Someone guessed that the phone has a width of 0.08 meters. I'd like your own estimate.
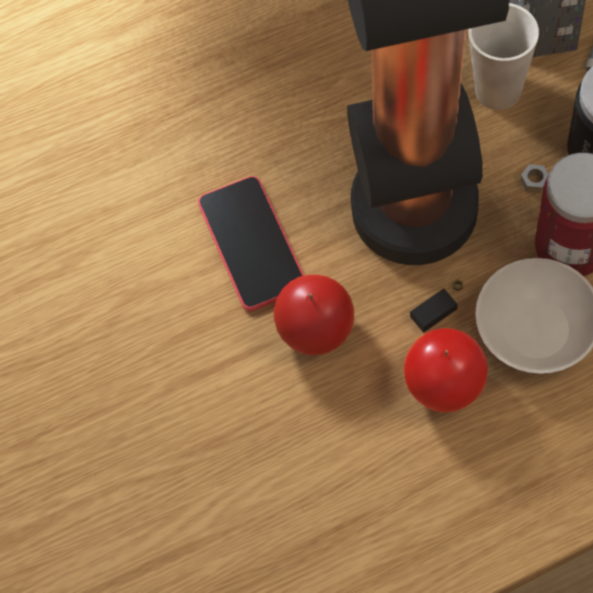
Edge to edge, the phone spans 0.07 meters.
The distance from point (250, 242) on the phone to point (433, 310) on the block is 0.2 meters.
